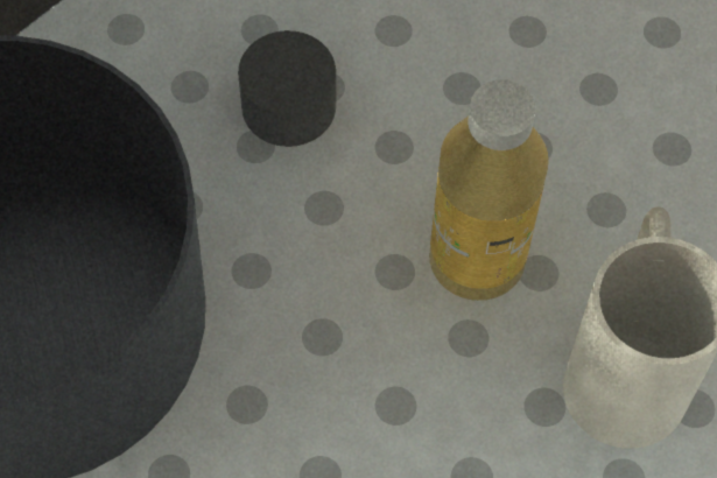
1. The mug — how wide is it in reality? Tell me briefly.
The mug measures 6.3 centimeters across.
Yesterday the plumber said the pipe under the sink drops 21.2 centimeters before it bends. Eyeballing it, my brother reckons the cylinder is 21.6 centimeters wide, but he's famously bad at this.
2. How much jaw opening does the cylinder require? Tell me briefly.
Width-wise, the cylinder comes in at 5.2 centimeters.
